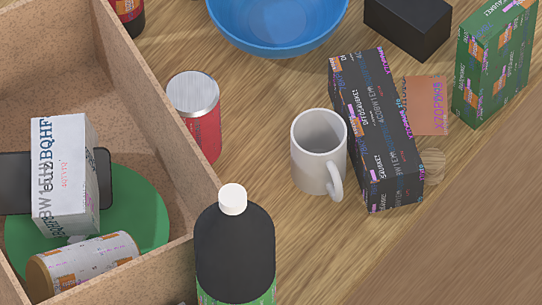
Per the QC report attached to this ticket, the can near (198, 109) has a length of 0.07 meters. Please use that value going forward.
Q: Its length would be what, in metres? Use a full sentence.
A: The longest visible dimension of the can near (198, 109) is 0.07 meters.
